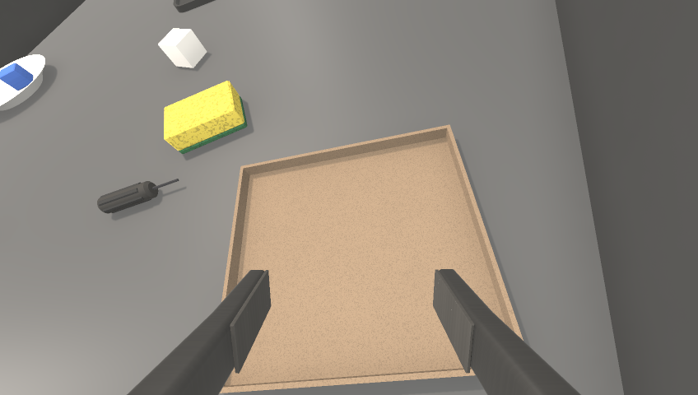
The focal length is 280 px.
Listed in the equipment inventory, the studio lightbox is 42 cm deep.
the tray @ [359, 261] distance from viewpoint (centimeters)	23
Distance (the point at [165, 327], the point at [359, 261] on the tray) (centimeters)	18
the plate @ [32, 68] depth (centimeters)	54
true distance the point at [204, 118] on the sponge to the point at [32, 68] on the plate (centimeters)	53
